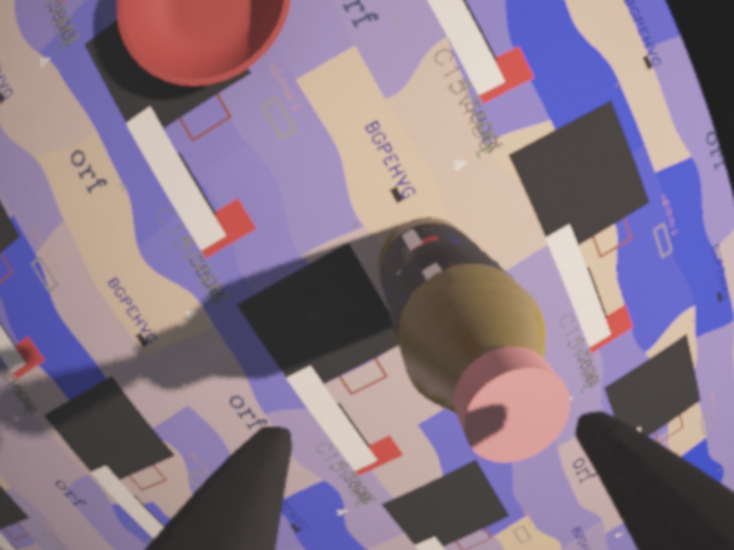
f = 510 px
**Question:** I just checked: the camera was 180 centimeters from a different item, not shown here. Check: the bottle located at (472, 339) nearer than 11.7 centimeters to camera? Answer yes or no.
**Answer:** no

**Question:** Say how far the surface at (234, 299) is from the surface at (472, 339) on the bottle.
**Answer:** 15.8 centimeters

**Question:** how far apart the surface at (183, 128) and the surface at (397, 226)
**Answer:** 12 centimeters

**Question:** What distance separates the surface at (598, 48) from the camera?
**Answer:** 23.6 centimeters

